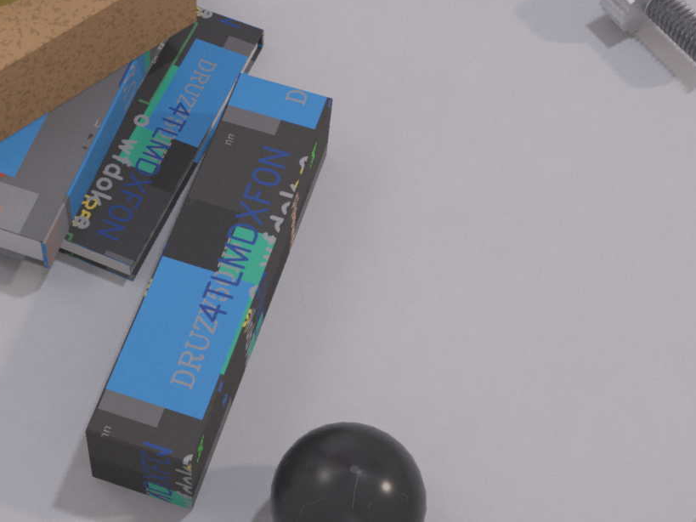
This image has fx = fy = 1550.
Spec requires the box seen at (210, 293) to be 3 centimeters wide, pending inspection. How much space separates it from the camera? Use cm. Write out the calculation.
Actual span ≈ 4.8 cm
Edge pixels: (156, 266), (268, 308)
Apparent span = √((268 - 156)² + (308 - 266)²) = 120 px
Distance from the camera = focal length · actual span / apparent span = 1550 · 4.8 / 120 = 62.0 cm
